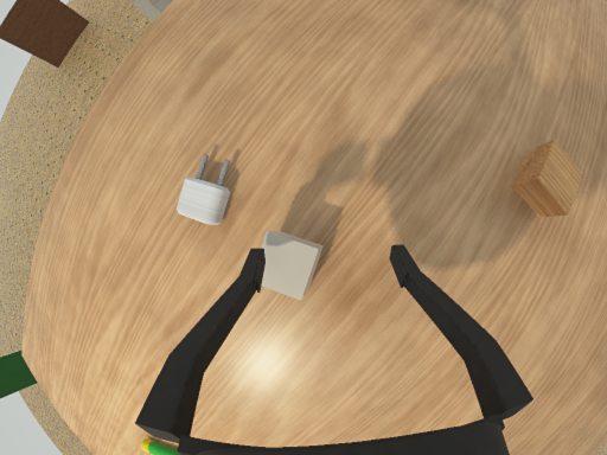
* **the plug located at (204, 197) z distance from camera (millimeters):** 172
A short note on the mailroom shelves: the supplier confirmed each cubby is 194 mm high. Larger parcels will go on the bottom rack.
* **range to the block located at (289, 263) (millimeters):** 152
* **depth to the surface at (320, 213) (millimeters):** 181
